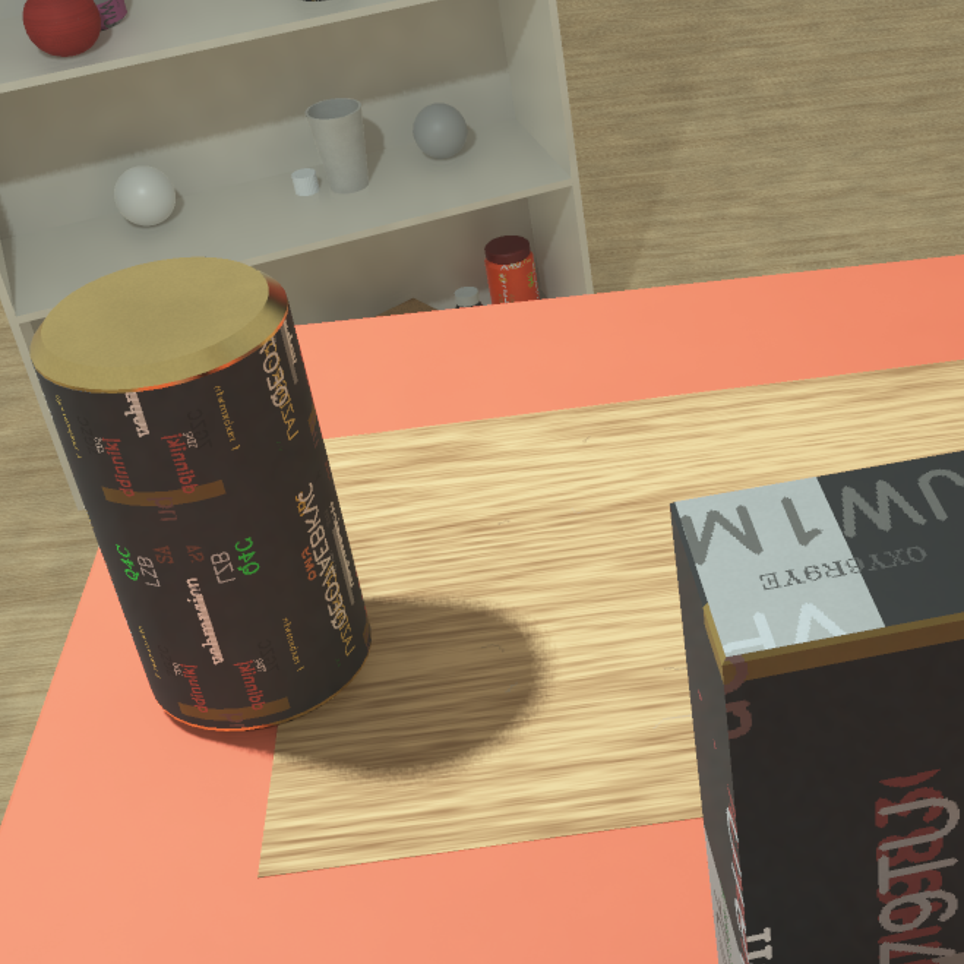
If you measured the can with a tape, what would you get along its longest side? 5.2 inches
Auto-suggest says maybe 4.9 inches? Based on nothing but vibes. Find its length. 5.2 inches
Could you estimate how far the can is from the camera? 16.8 inches
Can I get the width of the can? 2.5 inches
